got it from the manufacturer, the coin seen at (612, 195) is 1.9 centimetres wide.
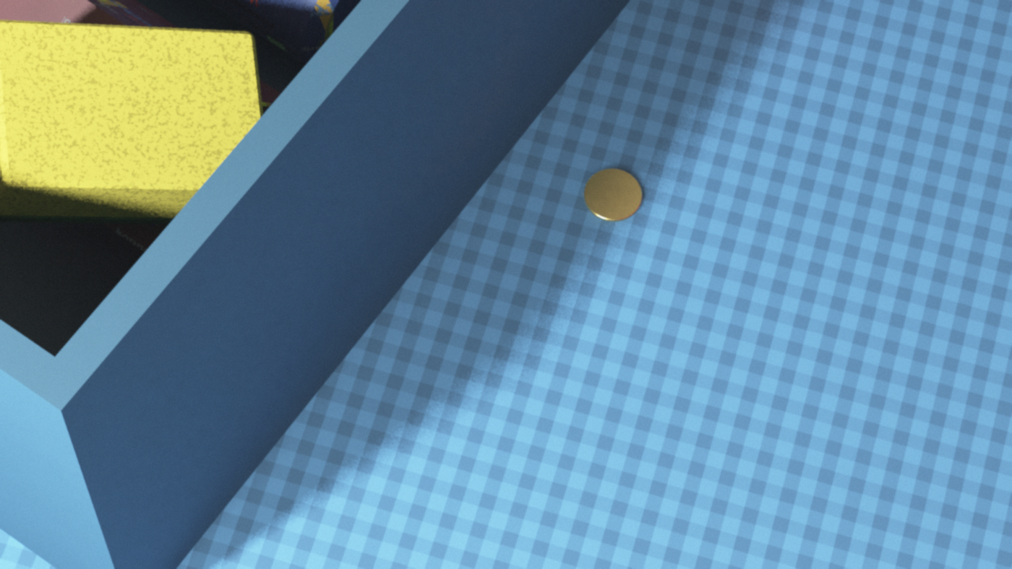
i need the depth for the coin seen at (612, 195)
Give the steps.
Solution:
Actual size ≈ 1.9 cm, as given
Edges: (584, 194), (641, 194)
Size in pixels = 641 − 584 = 57 px
Focal length ≈ 2380 px
Distance = focal length × actual size ÷ size in pixels = 2380 × 1.9 ÷ 57 = 79.3 cm
